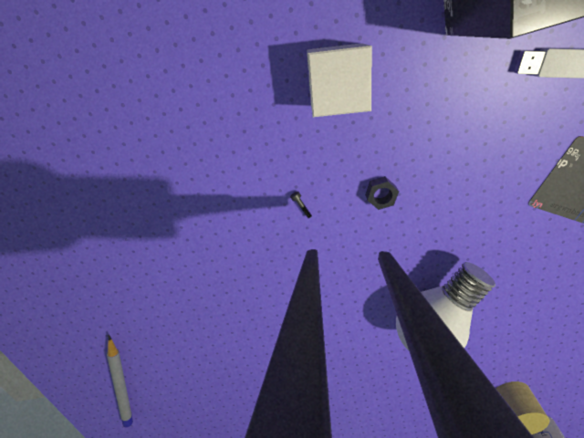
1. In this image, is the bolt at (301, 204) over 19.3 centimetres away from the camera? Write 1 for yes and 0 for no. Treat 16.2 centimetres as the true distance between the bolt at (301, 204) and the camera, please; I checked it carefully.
0
